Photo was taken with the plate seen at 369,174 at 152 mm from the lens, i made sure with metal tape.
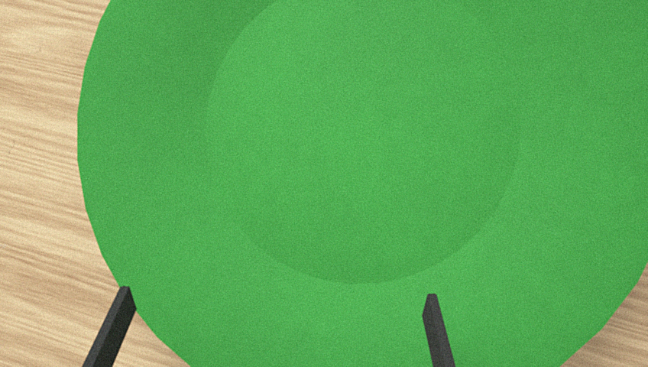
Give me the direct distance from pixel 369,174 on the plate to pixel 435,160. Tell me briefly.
I get 23 mm.
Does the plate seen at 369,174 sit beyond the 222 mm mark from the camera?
no
